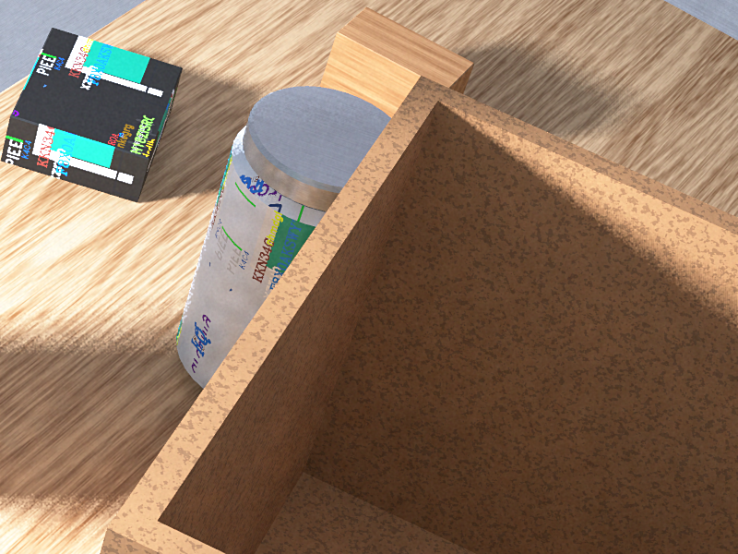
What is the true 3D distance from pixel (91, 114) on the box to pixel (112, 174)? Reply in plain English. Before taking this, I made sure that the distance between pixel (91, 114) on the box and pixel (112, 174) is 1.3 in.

Straight line: 1.3 in.

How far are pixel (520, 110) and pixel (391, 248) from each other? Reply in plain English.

Straight line: 15.3 in.

